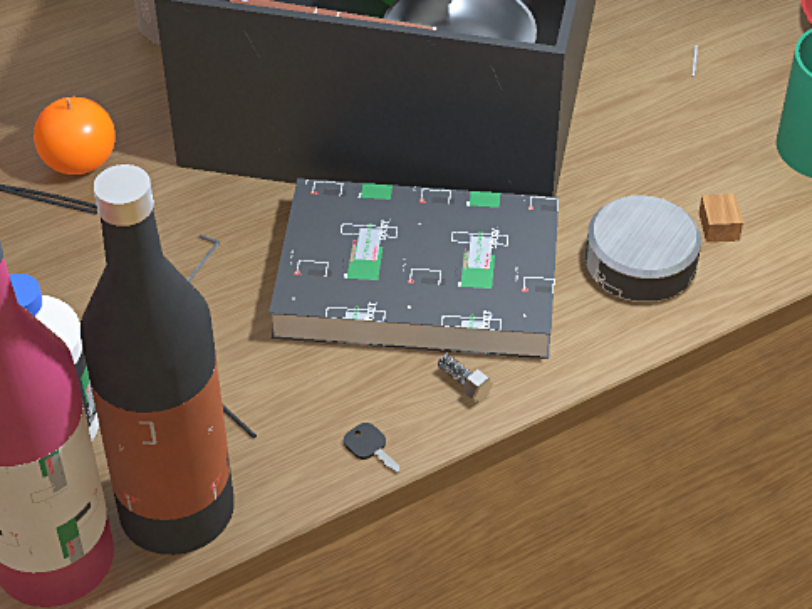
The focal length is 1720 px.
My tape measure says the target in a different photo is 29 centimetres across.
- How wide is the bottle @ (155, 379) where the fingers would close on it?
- approximately 7.2 centimetres
